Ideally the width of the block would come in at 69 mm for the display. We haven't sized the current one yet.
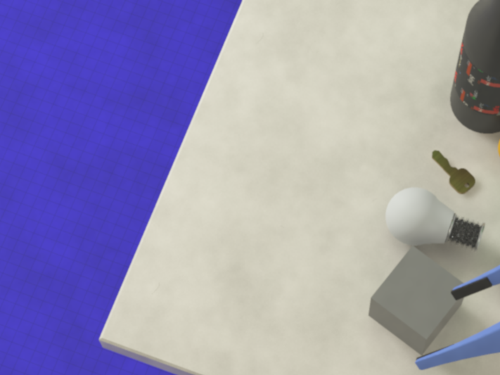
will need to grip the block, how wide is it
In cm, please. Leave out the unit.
5.8
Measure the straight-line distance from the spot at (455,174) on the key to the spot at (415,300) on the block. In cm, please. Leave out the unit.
13.5
